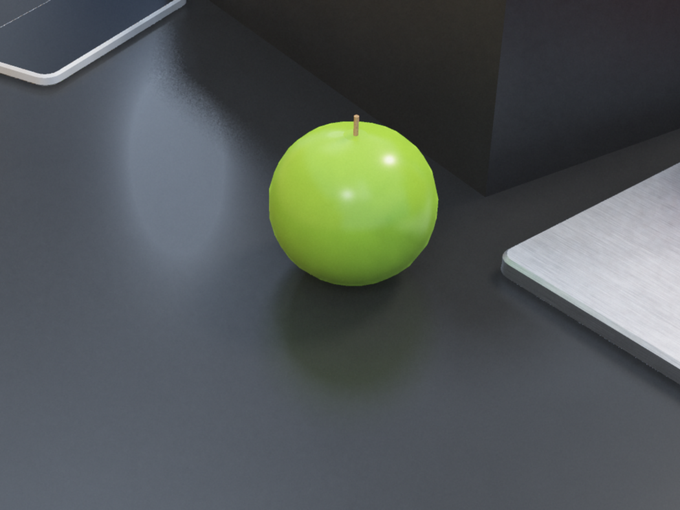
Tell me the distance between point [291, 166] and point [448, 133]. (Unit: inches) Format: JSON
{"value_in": 5.8}
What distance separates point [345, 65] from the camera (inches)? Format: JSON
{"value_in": 32.7}
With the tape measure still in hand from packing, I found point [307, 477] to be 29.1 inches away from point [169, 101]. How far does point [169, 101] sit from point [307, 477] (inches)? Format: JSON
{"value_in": 29.1}
